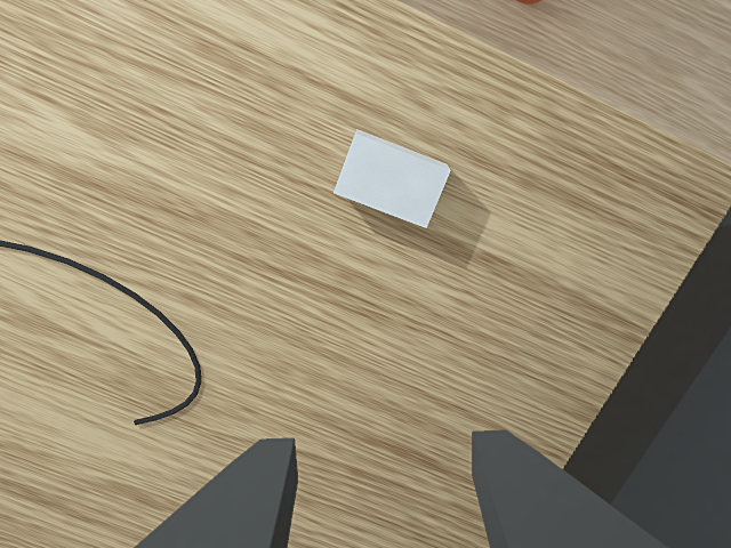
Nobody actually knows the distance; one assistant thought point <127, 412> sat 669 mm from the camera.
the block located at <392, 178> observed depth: 403 mm.
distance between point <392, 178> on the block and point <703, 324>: 317 mm.
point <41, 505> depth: 520 mm.
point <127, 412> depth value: 492 mm.
